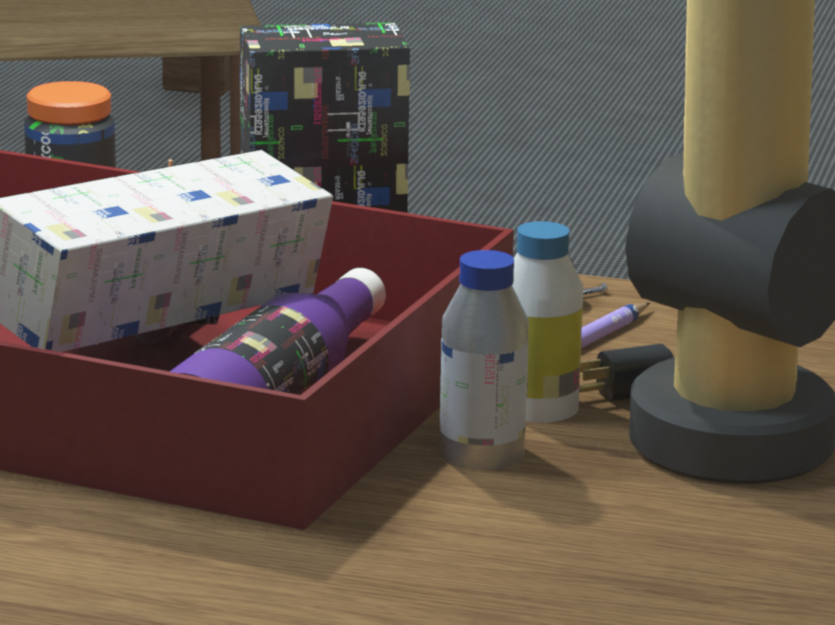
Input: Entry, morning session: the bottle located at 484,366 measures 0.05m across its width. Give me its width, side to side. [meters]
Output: 0.05m.
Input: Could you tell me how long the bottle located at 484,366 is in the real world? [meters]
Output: About 0.13m.
